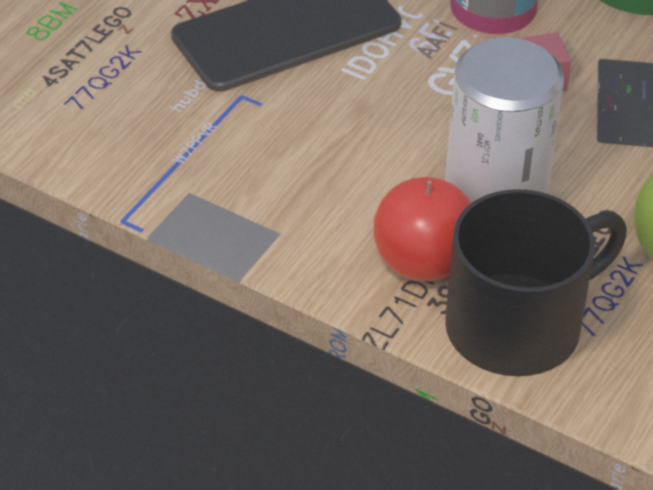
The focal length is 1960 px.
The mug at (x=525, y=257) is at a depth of 1211 mm.
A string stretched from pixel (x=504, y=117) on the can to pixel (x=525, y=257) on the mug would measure 98 mm.
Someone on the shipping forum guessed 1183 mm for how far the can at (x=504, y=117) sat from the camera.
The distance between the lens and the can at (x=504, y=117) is 1163 mm.
